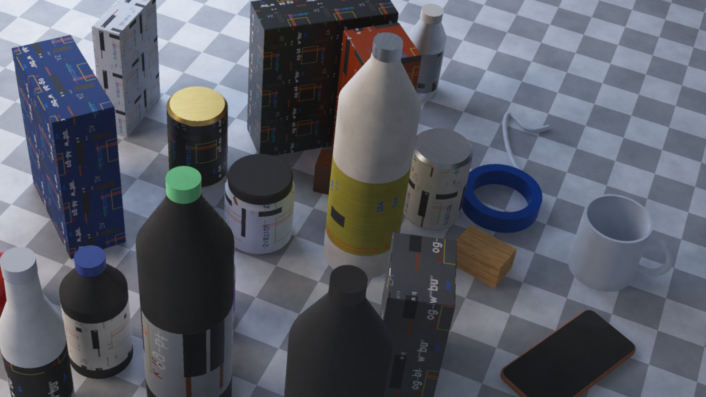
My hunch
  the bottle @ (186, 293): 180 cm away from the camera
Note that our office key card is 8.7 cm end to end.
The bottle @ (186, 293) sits 94.4 cm from the camera.
